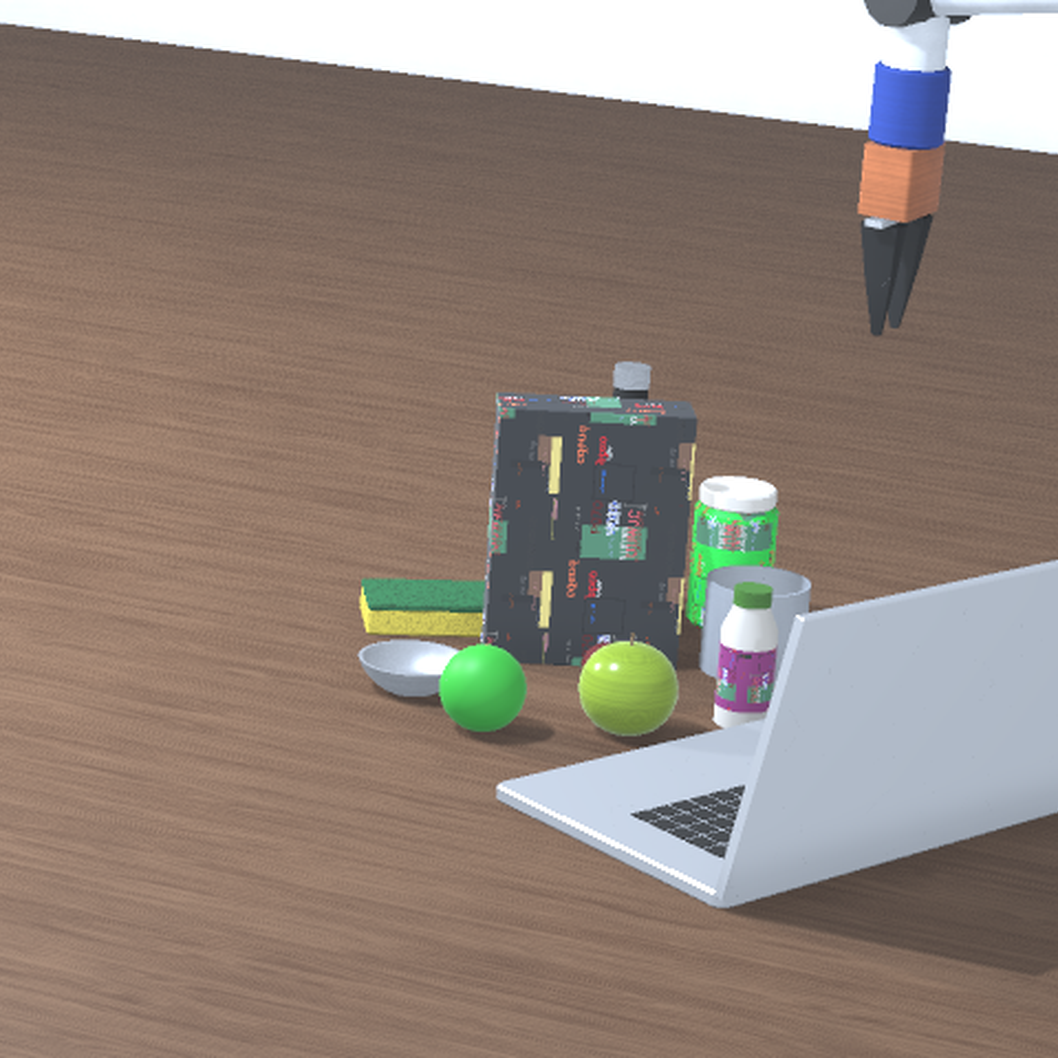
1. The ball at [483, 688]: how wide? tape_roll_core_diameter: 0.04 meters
I'd put it at 0.07 meters.
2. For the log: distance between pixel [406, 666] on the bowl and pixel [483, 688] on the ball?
About 0.16 meters.
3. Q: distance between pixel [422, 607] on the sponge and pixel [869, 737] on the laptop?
Around 0.6 meters.
